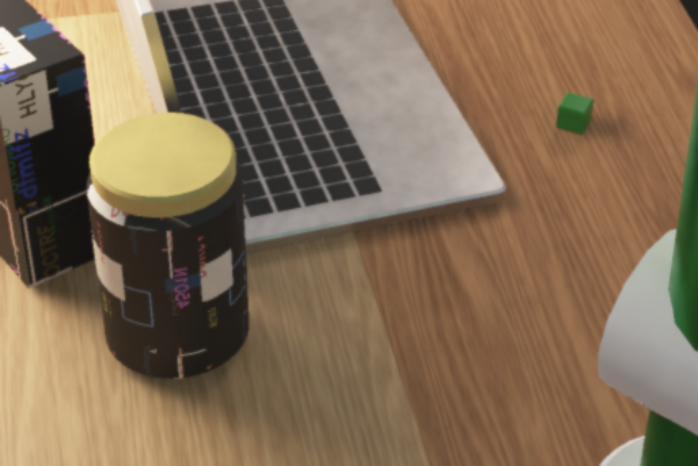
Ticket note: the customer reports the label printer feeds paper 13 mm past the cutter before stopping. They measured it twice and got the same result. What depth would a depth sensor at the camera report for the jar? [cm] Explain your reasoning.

Actual span ≈ 15.7 cm
Endpoints: (161, 113), (174, 377)
Apparent span = √((174 - 161)² + (377 - 113)²) = 264 px
Focal length ≈ 1560 px
Depth = focal length × actual span / apparent span = 1560 × 15.7 / 264 = 92.8 cm
